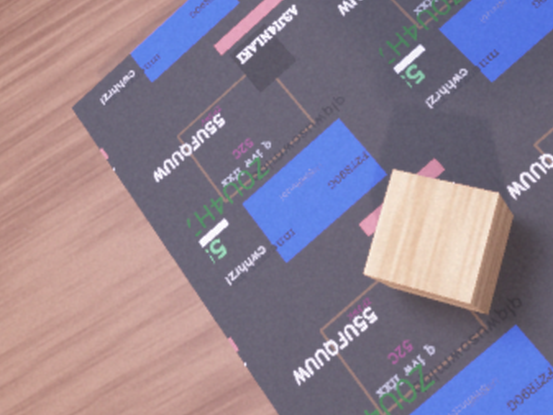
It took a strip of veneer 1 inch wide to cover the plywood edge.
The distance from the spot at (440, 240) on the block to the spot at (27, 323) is 6.2 inches.
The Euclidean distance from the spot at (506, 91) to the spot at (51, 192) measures 6.4 inches.
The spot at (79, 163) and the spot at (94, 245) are 1.2 inches apart.
